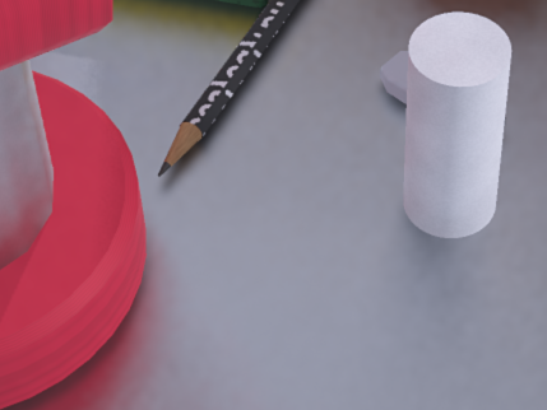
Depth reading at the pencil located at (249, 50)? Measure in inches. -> 24.9 inches.
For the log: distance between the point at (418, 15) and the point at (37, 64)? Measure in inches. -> 5.8 inches.
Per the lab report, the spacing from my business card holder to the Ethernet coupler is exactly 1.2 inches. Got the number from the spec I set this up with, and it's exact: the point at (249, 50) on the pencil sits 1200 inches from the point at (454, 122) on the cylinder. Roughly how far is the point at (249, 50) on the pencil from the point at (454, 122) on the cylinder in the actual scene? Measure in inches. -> I think there's been a mix-up: it looks like 4.7 inches, not 1200 inches.
